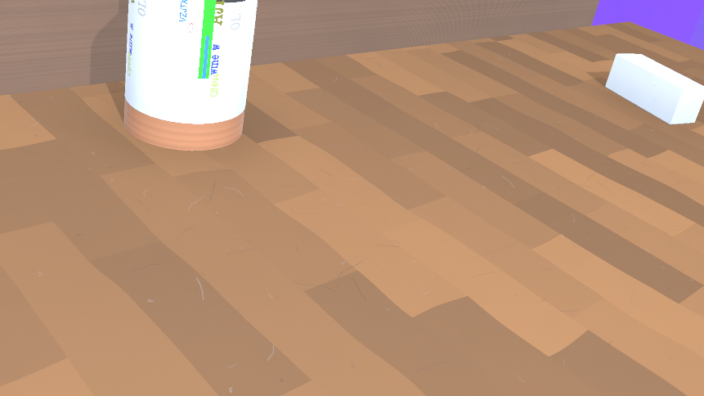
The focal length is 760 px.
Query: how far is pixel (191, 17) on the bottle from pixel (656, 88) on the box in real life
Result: About 364 millimeters.
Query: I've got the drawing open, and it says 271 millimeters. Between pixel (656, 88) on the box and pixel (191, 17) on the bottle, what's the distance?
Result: 271 millimeters.
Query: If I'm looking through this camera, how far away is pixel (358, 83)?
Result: About 380 millimeters.
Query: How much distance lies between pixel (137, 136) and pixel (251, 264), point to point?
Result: About 87 millimeters.
